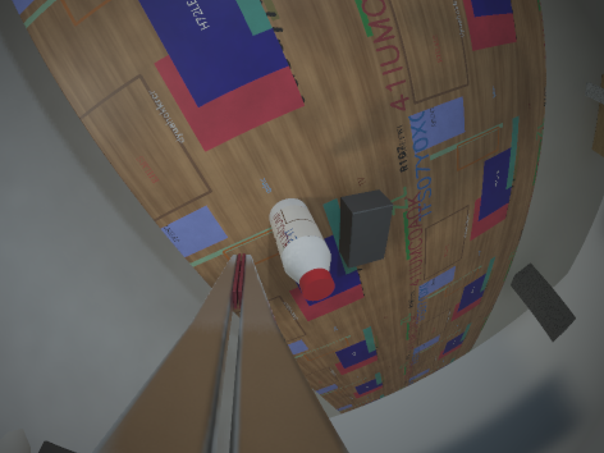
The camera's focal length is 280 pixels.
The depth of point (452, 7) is 0.22 metres.
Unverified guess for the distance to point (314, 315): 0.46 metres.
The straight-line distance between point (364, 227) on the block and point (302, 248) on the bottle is 0.1 metres.
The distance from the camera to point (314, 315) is 0.48 metres.
